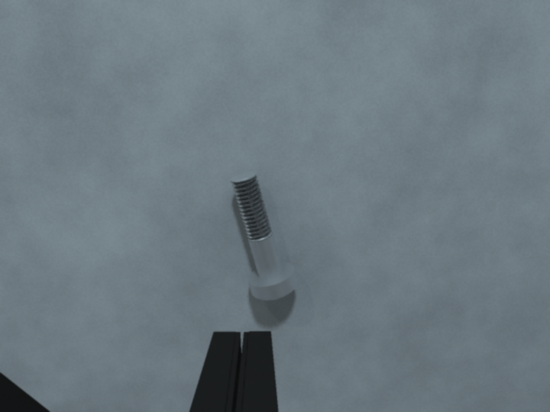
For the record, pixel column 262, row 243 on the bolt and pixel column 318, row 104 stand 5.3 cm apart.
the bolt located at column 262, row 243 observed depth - 16.6 cm
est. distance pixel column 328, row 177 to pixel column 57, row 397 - 15.2 cm
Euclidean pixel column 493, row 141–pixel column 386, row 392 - 11.7 cm
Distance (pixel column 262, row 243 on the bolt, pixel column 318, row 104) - 5.3 cm
